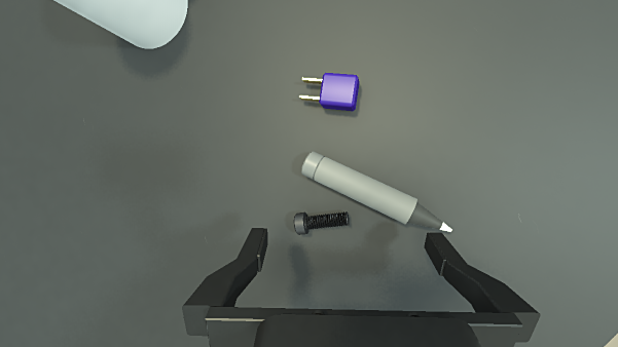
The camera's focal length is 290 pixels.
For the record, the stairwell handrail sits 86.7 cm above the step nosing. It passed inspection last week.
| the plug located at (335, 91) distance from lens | 19.6 cm. |
